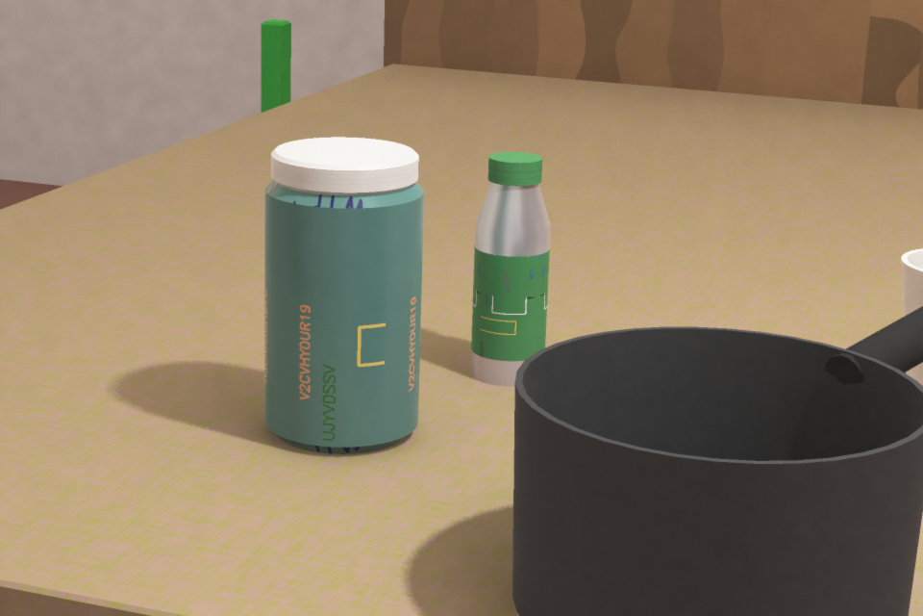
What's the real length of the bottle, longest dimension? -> 13.2 cm
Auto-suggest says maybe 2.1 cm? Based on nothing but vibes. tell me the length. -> 13.2 cm
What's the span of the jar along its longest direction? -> 16 cm
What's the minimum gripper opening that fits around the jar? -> 7.8 cm
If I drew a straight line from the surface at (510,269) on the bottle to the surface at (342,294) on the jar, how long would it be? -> 14.8 cm
